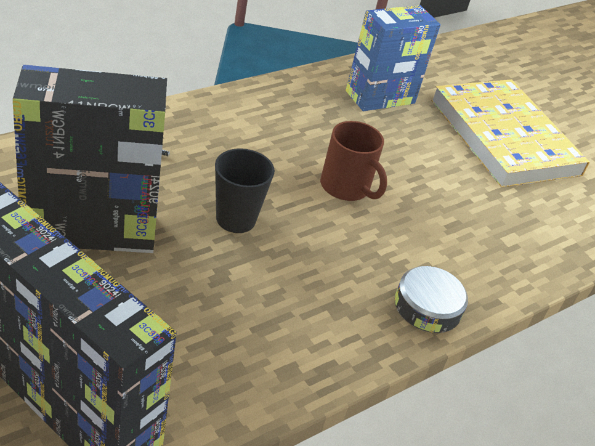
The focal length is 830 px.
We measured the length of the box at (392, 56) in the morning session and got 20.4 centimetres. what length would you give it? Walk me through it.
Actual size: about 20.4 cm (as stated)
No estimate is needed, so the answer is 20.4 cm.
